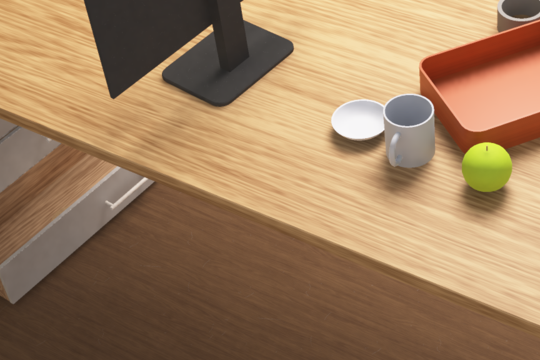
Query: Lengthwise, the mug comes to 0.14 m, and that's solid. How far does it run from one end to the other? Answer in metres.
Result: 0.14 m.
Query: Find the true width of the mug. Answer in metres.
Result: 0.09 m.
